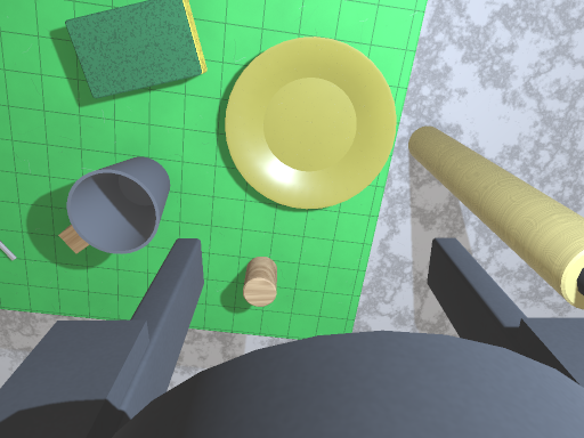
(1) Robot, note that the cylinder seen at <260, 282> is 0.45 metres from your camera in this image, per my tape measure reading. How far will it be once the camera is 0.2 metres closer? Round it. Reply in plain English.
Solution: Going by the figure you gave, it's 0.25 metres.
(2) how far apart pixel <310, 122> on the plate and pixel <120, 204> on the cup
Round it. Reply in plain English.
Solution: Straight line: 0.21 metres.
